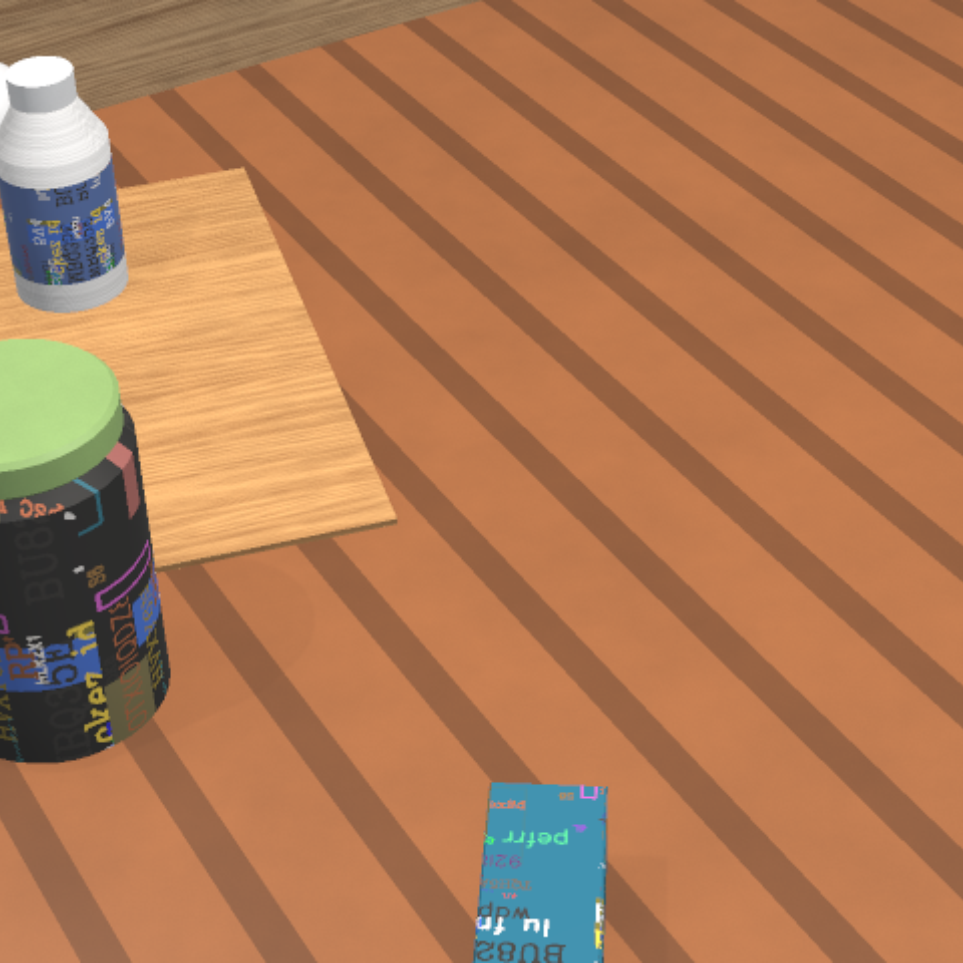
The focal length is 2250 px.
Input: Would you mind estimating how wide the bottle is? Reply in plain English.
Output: I'd say 0.05 m.
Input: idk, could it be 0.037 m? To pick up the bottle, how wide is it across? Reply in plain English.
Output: Approximately 0.05 m.
